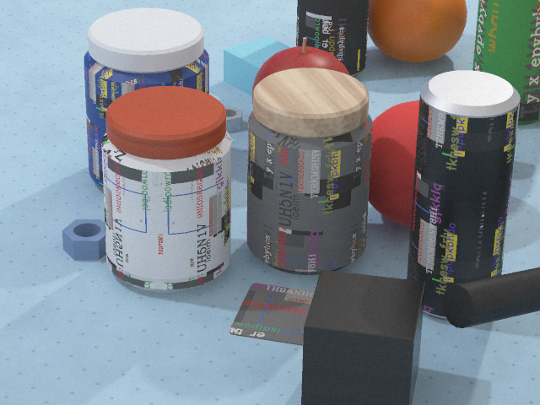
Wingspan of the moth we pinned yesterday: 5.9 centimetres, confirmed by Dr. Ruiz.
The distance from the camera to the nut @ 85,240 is 90.2 centimetres.
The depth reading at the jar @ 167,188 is 83.9 centimetres.
